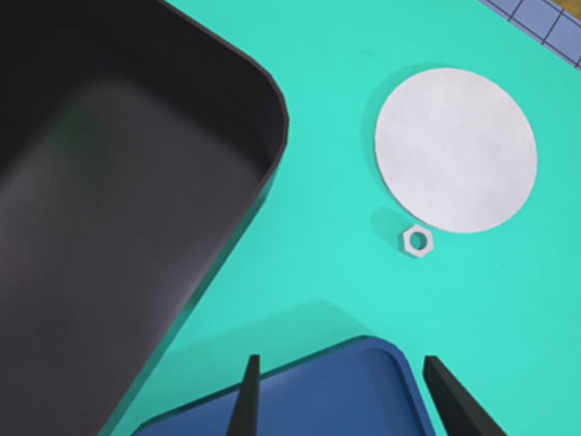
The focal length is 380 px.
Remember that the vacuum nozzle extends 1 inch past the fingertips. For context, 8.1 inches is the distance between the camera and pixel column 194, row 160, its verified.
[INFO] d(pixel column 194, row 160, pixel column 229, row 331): 3.6 inches
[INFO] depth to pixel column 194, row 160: 8.1 inches
